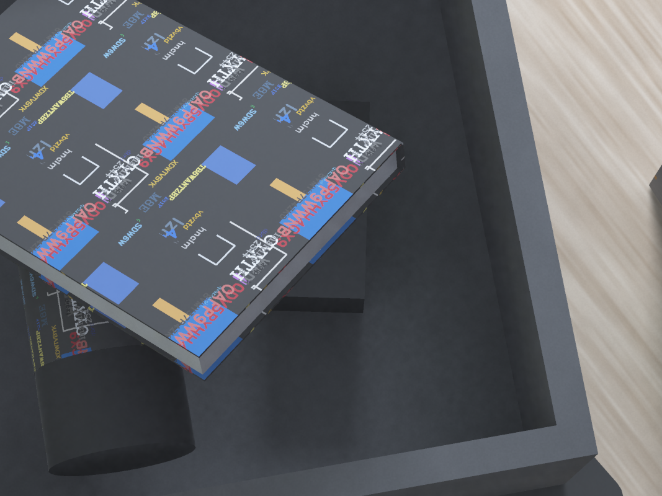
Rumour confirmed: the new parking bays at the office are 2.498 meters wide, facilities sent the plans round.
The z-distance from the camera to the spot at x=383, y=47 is 1.007 meters.
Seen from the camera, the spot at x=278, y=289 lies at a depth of 0.823 meters.
